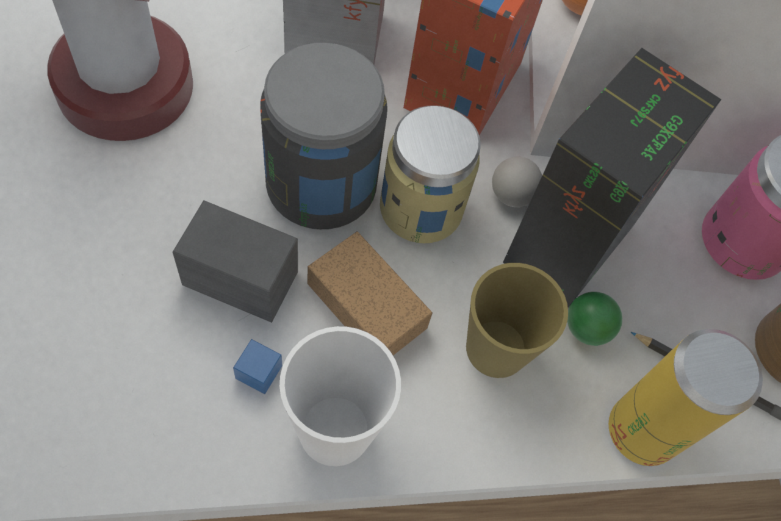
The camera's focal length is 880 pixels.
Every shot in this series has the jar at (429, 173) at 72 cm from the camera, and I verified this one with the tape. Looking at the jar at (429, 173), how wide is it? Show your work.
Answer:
Distance from the camera ≈ 72.0 cm (from the question)
Edge pixels: (386, 163), (472, 185)
Apparent size = sqrt((472 - 386)^2 + (185 - 163)^2) = 89 px
Physical size = distance from the camera * apparent size / focal length = 72.0 * 89 / 880 = 7.3 cm
